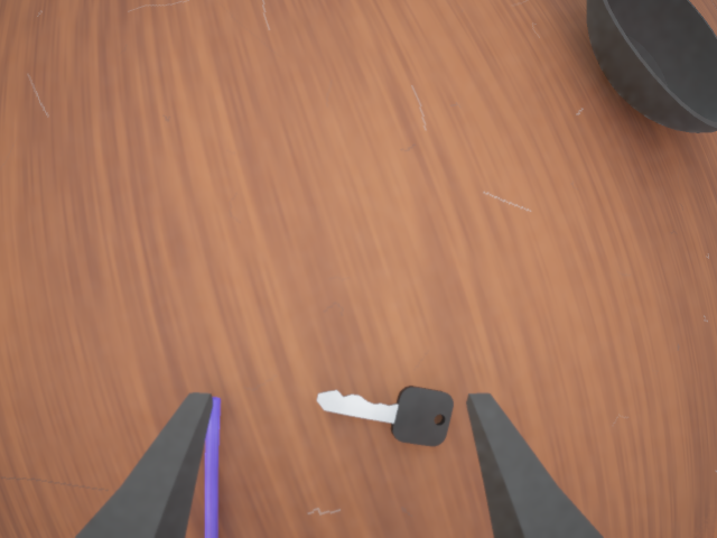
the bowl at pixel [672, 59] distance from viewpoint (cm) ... 18
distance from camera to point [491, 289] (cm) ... 15
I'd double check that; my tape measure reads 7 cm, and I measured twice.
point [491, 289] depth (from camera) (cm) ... 7
